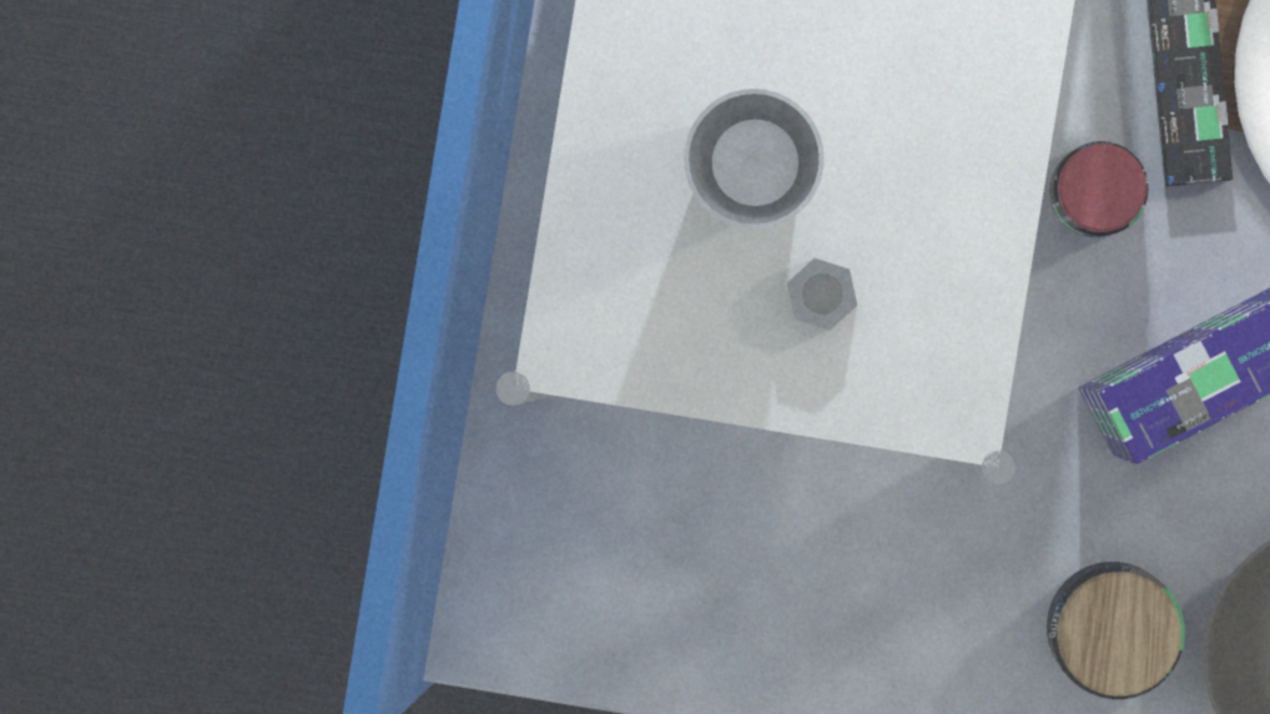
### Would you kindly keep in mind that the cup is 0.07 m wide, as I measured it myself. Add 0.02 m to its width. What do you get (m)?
0.09 m.

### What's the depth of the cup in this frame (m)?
3.03 m.

